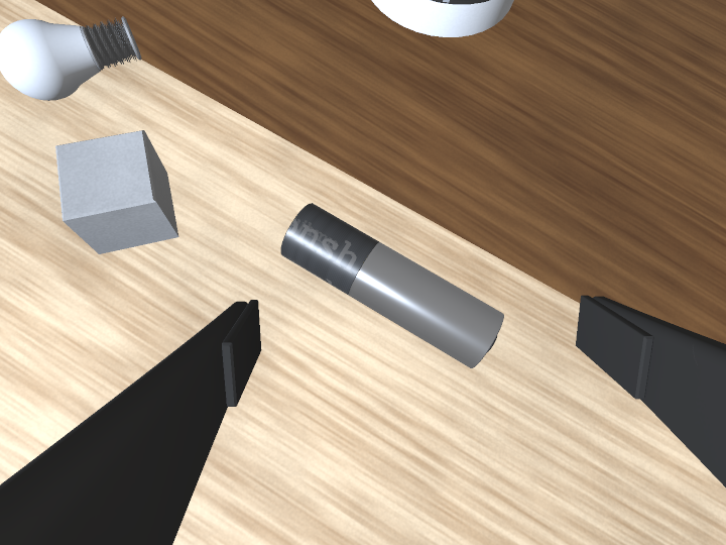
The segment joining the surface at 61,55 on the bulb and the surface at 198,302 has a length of 8.8 cm.
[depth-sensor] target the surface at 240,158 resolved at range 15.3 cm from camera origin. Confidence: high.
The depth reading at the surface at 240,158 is 15.3 cm.
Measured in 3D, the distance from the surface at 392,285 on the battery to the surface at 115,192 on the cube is 7.3 cm.
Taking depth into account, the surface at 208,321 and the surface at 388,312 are 5 cm apart.
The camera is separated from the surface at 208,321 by 13.4 cm.
